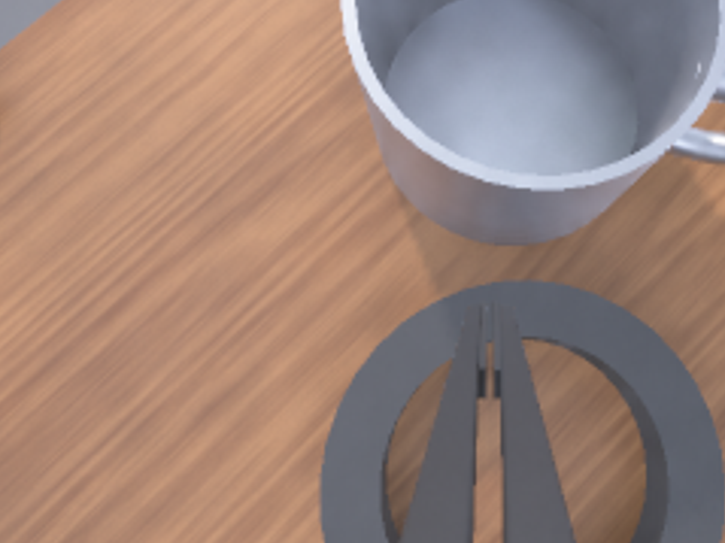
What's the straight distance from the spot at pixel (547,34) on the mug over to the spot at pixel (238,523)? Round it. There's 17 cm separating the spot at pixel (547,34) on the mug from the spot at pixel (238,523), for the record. Straight line: 17 cm.
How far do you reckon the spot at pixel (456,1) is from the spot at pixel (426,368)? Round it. I get 12 cm.
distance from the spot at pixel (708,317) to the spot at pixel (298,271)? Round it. 12 cm
